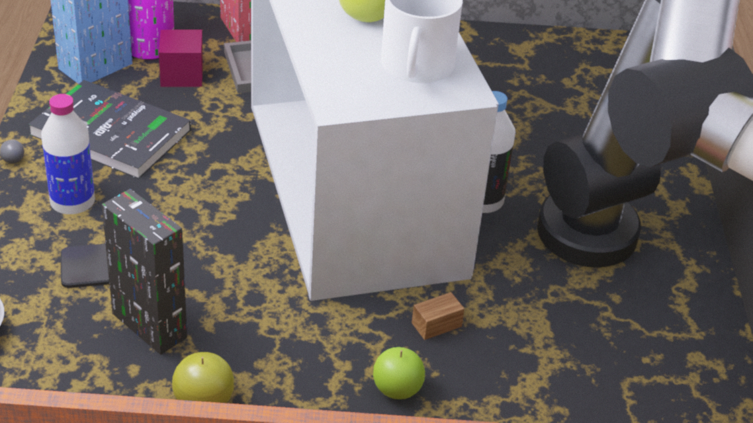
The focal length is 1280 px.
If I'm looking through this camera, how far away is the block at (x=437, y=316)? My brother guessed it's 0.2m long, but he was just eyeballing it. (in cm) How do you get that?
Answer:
Real size ≈ 6.5 cm
Edges: (413, 324), (463, 306)
Size in the image = √((463 − 413)² + (324 − 306)²) = 53 px
Distance = focal length × real size / size in the image = 1280 × 6.5 / 53 = 157.0 cm
